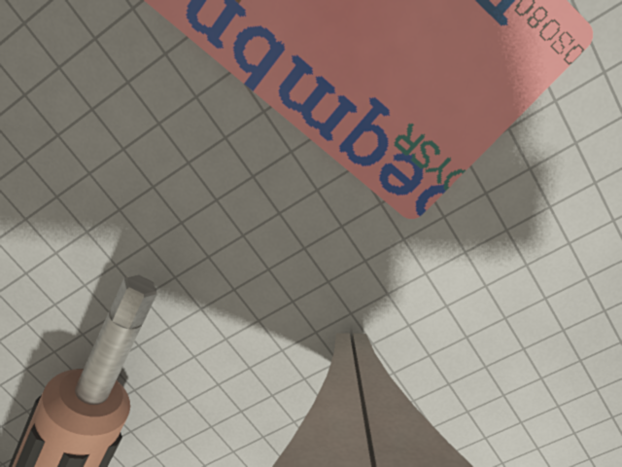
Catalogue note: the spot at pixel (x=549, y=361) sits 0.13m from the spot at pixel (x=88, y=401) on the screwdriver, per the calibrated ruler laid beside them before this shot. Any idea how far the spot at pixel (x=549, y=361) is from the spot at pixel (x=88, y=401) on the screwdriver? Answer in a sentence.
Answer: Between the spot at pixel (x=88, y=401) on the screwdriver and the spot at pixel (x=549, y=361), the distance is 0.13m.
